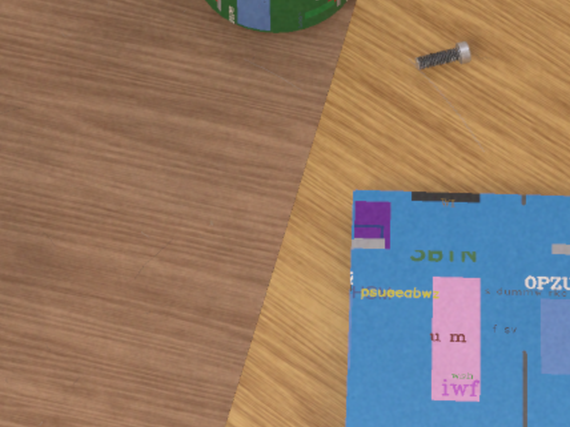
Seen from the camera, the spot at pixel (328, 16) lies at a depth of 116.7 centimetres.
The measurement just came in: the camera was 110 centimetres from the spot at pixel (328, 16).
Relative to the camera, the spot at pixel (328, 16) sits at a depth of 110 centimetres.
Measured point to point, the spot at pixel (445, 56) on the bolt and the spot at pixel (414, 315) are 12.4 centimetres apart.
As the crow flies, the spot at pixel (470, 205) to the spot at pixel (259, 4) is 11.9 centimetres.
